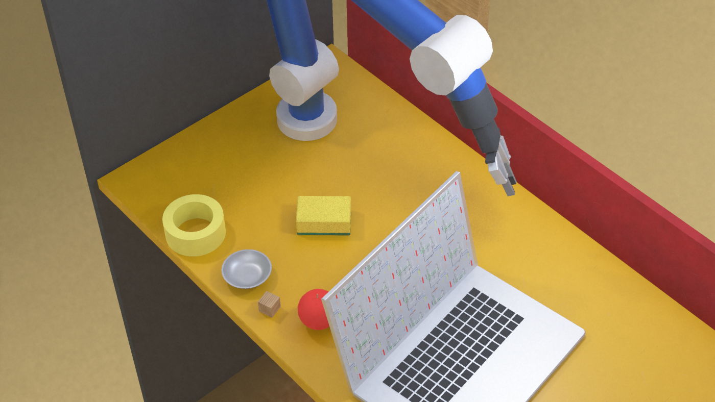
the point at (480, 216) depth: 7.8 feet.
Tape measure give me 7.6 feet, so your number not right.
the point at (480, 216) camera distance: 7.6 feet.
